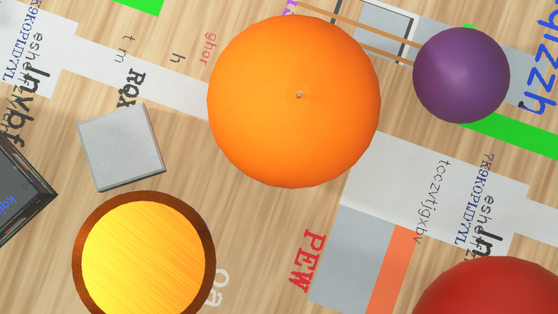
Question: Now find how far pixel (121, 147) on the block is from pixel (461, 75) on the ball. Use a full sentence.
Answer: Between pixel (461, 75) on the ball and pixel (121, 147) on the block, the distance is 150 mm.

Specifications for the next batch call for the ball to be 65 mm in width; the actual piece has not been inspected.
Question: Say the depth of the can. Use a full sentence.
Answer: The depth at the can is 550 mm.

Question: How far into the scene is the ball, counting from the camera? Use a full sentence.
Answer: The depth at the ball is 649 mm.

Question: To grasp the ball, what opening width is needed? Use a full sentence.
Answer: The true width of the ball is 42 mm.

